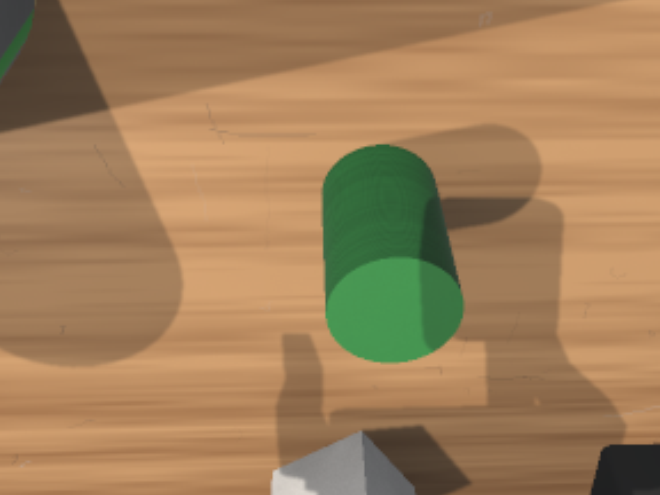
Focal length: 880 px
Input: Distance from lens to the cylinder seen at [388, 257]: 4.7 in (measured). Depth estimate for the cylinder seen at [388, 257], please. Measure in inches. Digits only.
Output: 4.7
